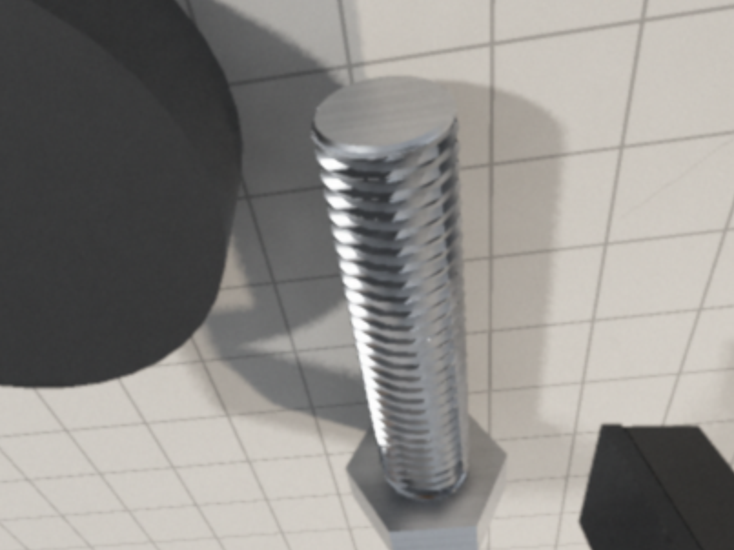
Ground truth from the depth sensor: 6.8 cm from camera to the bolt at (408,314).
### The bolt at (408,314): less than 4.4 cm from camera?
No

